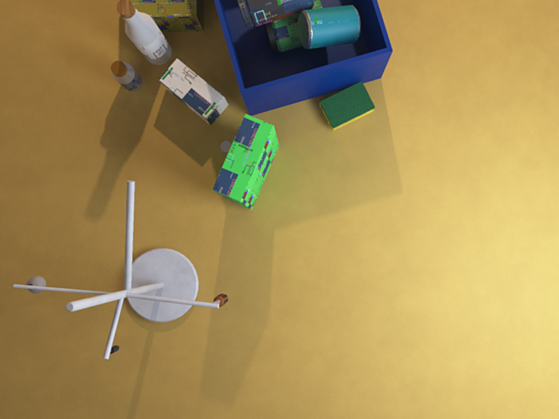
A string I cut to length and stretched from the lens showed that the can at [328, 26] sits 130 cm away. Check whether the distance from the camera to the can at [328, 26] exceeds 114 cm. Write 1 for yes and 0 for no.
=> 1
